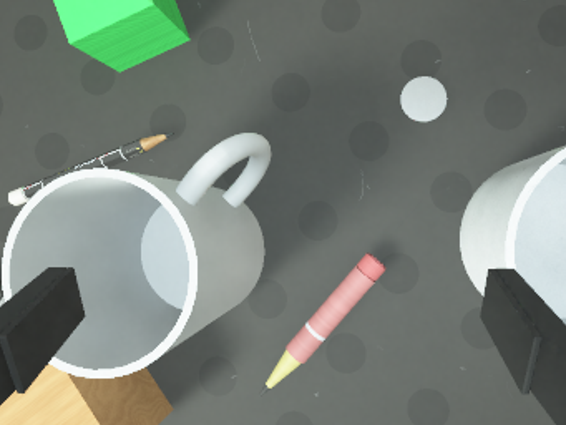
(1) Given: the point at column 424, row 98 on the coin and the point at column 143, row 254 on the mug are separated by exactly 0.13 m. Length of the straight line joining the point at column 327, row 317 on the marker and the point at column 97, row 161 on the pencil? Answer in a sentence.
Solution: Measured in 3D, the distance from the point at column 327, row 317 on the marker to the point at column 97, row 161 on the pencil is 0.114 m.
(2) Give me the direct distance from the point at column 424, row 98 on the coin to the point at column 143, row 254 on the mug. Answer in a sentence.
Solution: The Euclidean distance from the point at column 424, row 98 on the coin to the point at column 143, row 254 on the mug measures 0.13 m.
